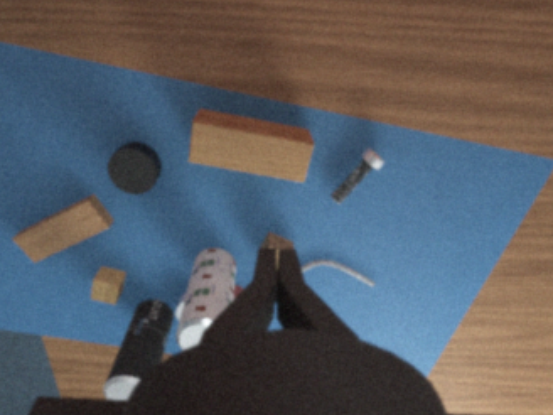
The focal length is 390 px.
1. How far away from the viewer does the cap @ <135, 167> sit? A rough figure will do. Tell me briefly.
Depth: 41 cm.
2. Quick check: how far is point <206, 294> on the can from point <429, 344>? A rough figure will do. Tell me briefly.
Estimated: 36 cm.
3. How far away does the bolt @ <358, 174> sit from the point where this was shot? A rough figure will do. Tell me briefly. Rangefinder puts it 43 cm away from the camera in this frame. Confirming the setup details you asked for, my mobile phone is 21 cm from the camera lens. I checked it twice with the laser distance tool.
43 cm from the camera.
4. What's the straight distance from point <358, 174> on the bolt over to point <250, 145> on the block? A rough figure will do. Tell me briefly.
Straight line: 13 cm.
